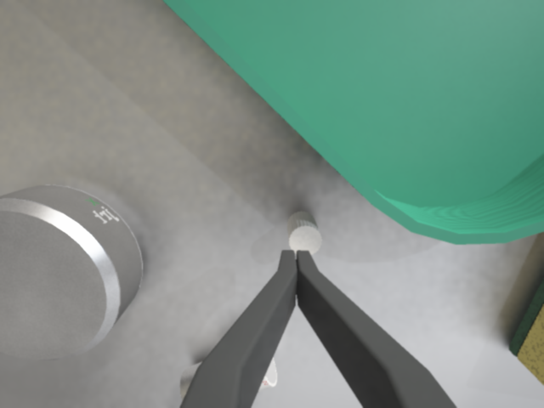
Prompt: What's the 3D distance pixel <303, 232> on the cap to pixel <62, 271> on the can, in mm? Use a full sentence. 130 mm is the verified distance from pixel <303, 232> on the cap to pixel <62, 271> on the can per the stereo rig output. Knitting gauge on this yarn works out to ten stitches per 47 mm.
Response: The 3D distance between pixel <303, 232> on the cap and pixel <62, 271> on the can comes to 130 mm.

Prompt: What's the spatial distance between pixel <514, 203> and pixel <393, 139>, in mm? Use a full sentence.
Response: As the crow flies, pixel <514, 203> to pixel <393, 139> is 74 mm.

